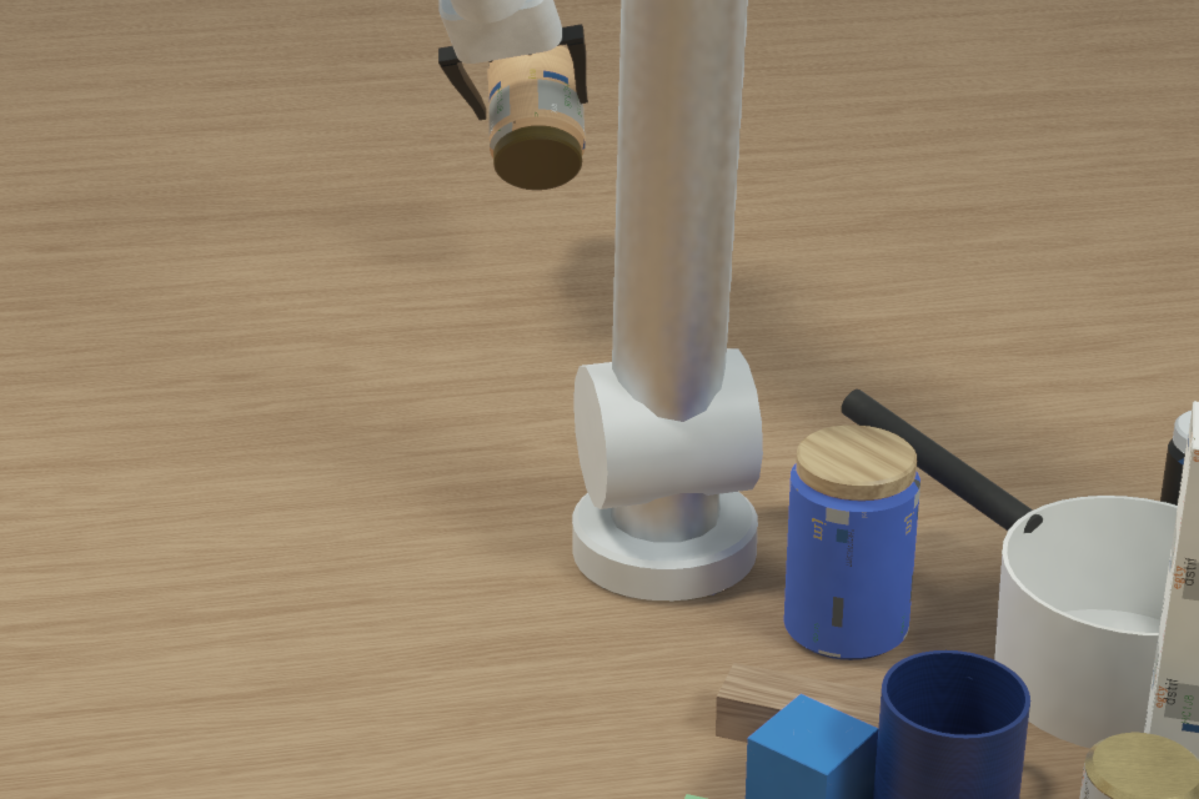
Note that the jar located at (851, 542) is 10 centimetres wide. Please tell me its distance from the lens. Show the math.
Real size ≈ 10.0 cm (as stated)
Opposite edges: (788, 537), (914, 547)
Size in pixels = √((914 − 788)² + (547 − 537)²) = 126 px
Focal length ≈ 2100 px
Distance from the camera = focal length × real size / size in pixels = 2100 × 10.0 / 126 = 166.7 cm
